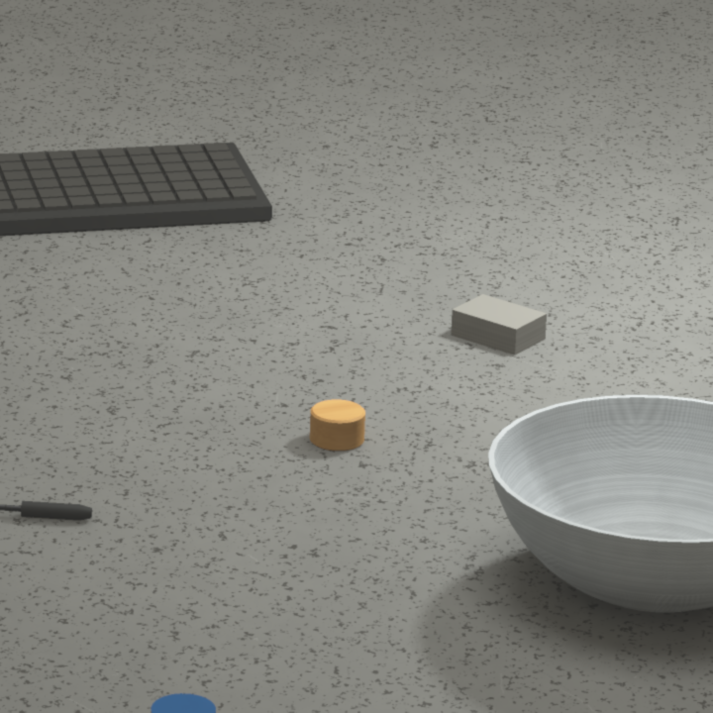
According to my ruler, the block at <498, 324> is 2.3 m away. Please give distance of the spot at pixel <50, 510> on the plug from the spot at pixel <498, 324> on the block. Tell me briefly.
Straight line: 0.4 m.

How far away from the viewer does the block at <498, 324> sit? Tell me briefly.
2.3 m, as you mentioned.

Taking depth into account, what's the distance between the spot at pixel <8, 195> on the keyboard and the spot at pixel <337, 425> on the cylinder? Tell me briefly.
It comes to 0.5 m.

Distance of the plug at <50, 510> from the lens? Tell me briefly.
It's 2.1 m away.

